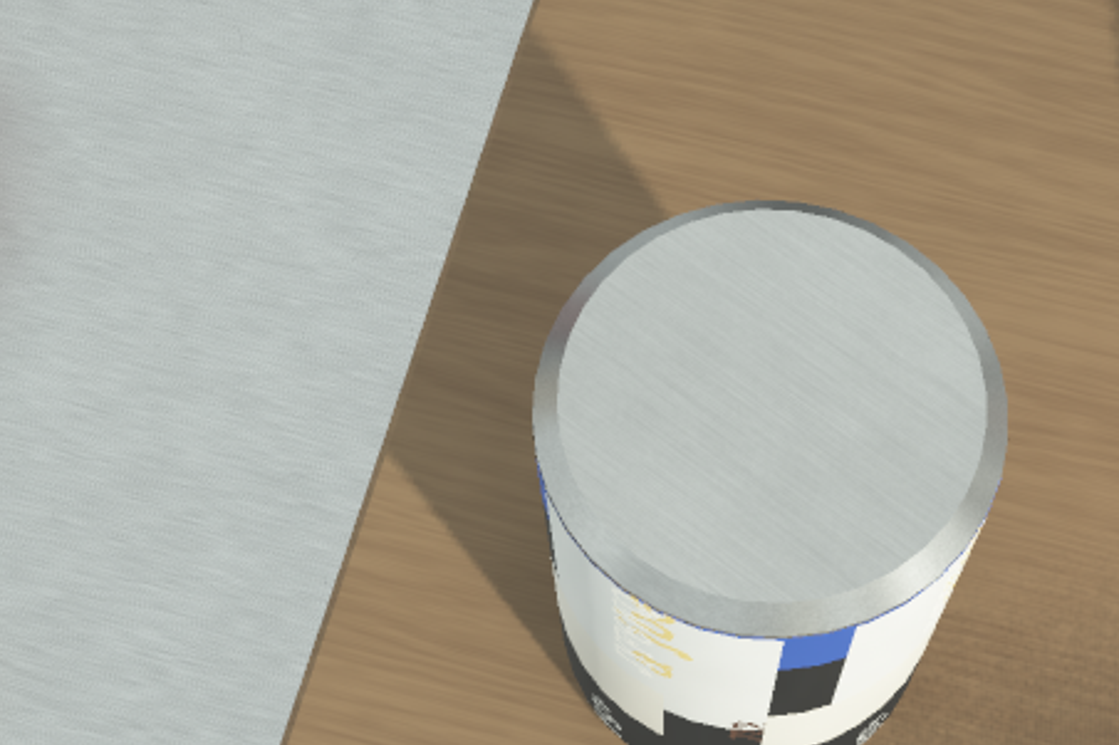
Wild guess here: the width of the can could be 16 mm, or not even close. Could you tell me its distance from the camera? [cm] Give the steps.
Physical size: about 7.1 cm
Endpoints: (536, 387), (953, 581)
Size in the image = sqrt((953 - 536)^2 + (581 - 387)^2) = 460 px
Focal length: about 1910 px
Depth = focal length * physical size / size in the image = 1910 * 7.1 / 460 = 29.5 cm
